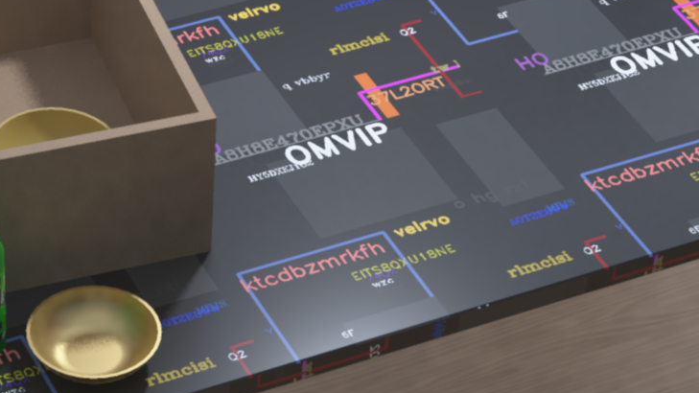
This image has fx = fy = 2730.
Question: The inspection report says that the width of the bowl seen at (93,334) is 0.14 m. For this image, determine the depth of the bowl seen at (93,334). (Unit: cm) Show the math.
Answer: Real span ≈ 14.0 cm (given)
Endpoints: (27, 335), (160, 335)
Span in the image = 160 - 27 = 133 px
Depth = focal length · real span / span in the image = 2730 · 14.0 / 133 = 287.4 cm
